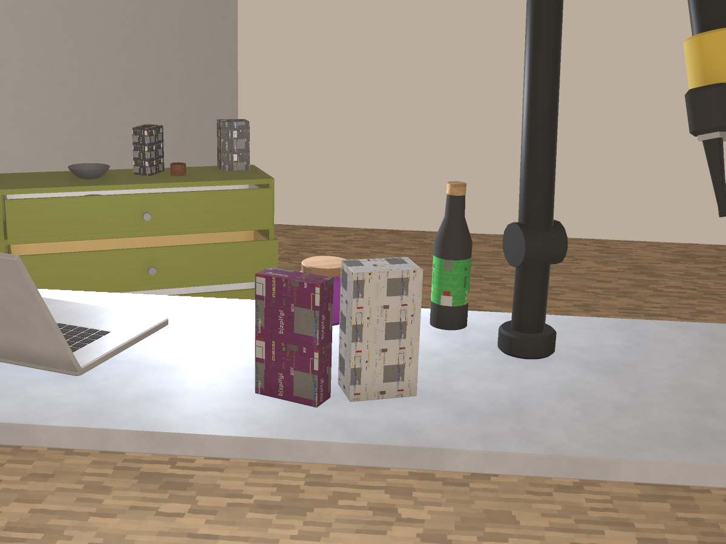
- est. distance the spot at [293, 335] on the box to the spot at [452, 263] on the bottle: 15 inches
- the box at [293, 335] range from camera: 49 inches
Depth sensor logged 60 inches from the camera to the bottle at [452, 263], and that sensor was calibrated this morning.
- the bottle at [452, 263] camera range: 60 inches
